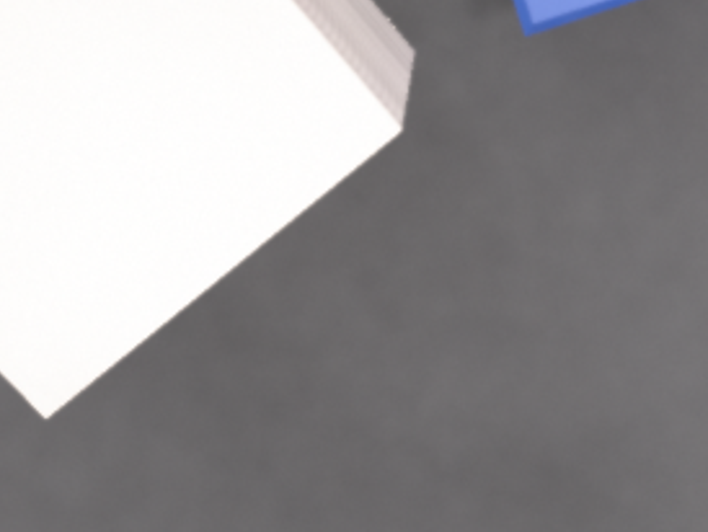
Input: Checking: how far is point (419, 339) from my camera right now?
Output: 0.212 m
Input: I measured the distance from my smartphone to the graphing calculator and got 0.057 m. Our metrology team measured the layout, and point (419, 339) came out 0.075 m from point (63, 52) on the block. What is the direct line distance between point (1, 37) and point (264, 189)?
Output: 0.031 m
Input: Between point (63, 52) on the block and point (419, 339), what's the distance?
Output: 0.075 m
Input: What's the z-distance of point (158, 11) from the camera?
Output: 0.153 m
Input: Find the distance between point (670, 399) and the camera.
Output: 0.211 m
